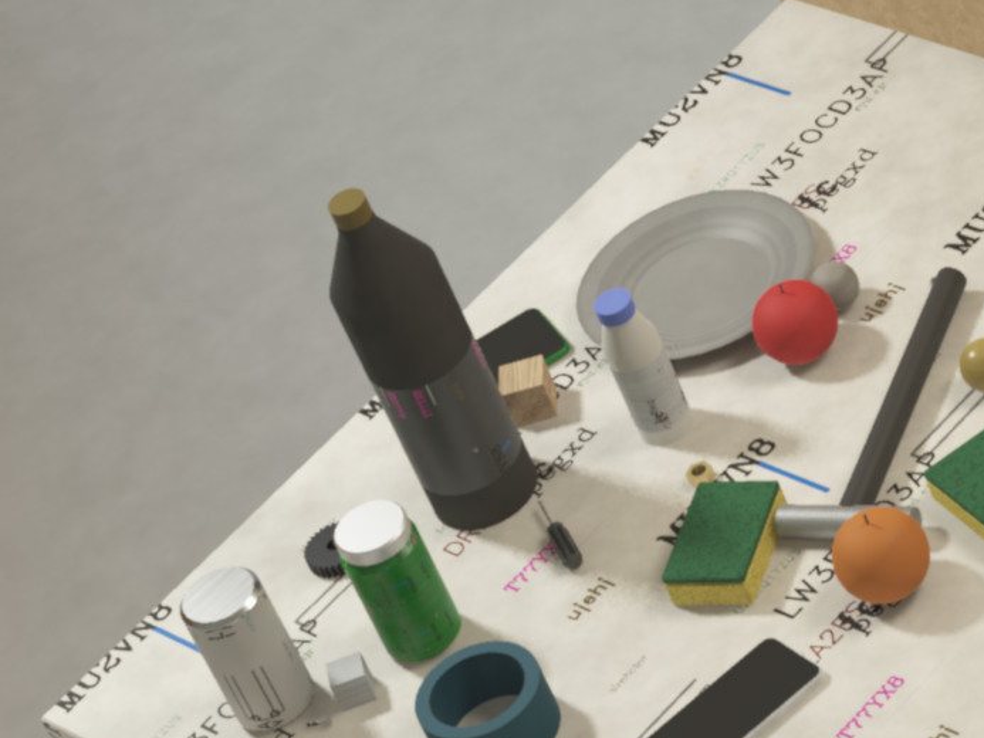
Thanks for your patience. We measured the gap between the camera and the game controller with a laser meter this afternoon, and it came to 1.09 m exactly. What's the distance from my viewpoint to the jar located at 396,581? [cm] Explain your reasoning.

Actual span ≈ 6.4 cm
Opposite edges: (359, 599), (434, 562)
Span in pixels = √((434 - 359)² + (599 - 562)²) = 84 px
Focal length ≈ 4820 px
Distance = focal length × actual span / span in pixels = 4820 × 6.4 / 84 = 367.2 cm
